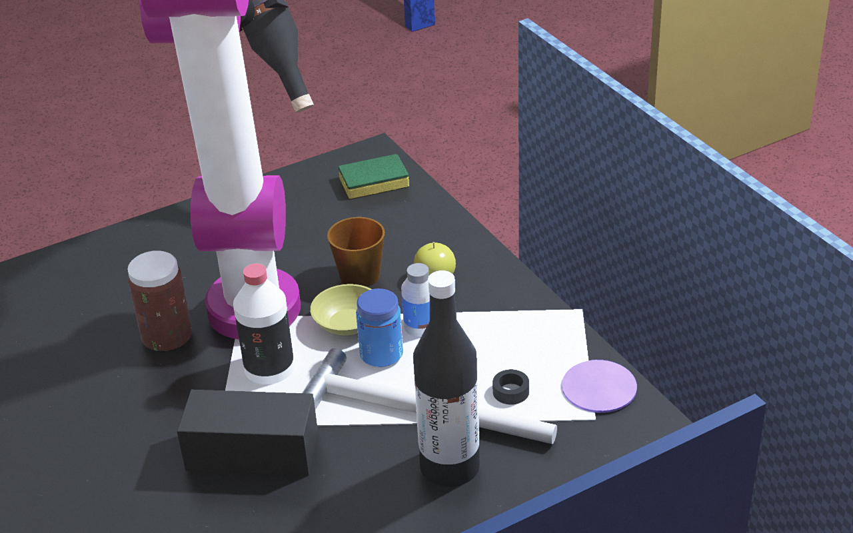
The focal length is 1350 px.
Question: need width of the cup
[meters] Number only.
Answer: 0.07

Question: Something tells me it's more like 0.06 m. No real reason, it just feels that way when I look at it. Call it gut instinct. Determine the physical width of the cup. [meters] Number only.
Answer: 0.07

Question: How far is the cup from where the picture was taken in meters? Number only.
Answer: 1.96

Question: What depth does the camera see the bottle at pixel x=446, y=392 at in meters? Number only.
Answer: 1.59

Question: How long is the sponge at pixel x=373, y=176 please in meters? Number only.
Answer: 0.11

